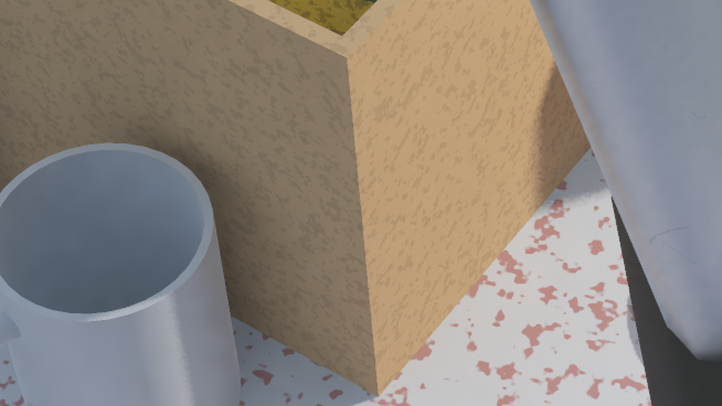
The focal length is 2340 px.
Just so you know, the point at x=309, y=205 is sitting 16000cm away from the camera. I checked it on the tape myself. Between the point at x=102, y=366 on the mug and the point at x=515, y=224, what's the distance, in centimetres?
18cm
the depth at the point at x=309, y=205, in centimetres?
That 16000cm doesn't fit this picture. I'd estimate 75cm.
